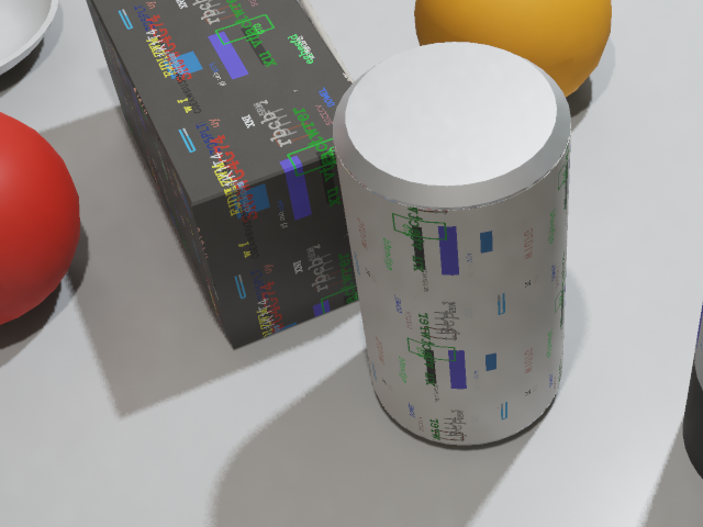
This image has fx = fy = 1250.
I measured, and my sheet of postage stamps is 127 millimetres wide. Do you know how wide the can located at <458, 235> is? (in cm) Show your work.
Depth ≈ 36.3 cm
Opposite edges: (350, 243), (566, 243)
Size in the image = 566 − 350 = 216 px
Real size = depth × size in the image ÷ focal length = 36.3 × 216 ÷ 1250 = 6.3 cm
